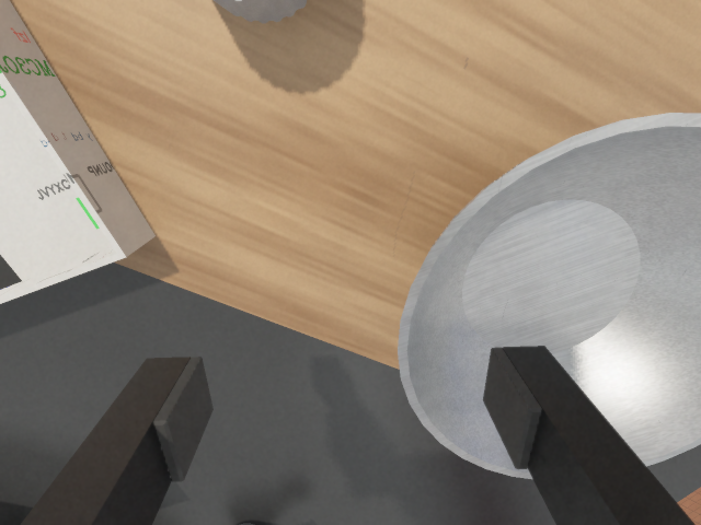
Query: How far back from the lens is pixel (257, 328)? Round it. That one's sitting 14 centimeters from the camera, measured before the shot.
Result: 14 centimeters
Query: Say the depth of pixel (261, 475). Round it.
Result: 17 centimeters
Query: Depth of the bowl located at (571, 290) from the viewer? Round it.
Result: 13 centimeters
